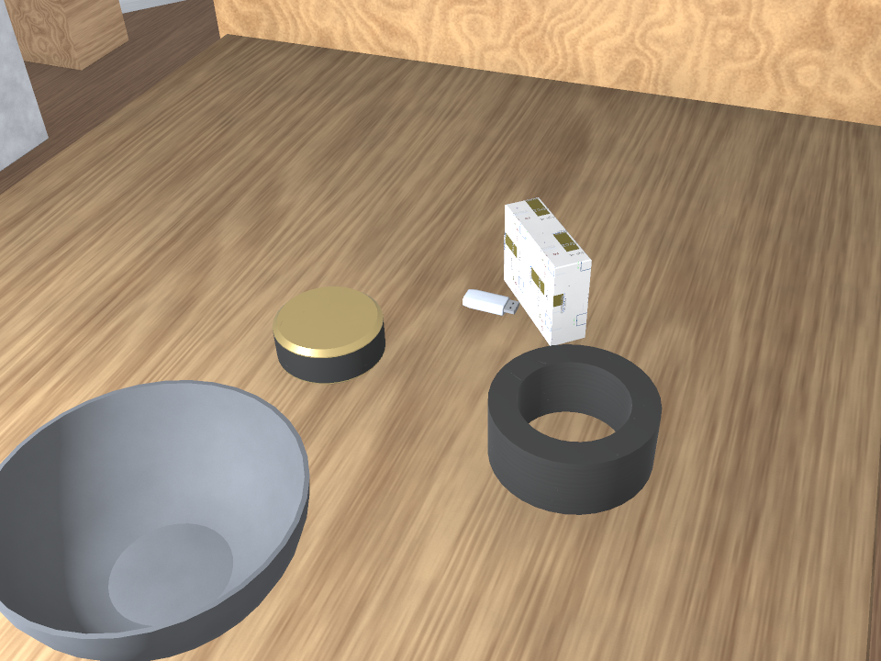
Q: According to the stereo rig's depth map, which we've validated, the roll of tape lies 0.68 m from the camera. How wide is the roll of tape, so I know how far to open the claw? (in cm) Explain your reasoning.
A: Depth = 68.0 cm (your figure)
Edge pixels: (487, 429), (658, 429)
Apparent size = 658 - 487 = 171 px
Focal length: about 950 px
Physical size = depth * apparent size / focal length = 68.0 * 171 / 950 = 12.2 cm
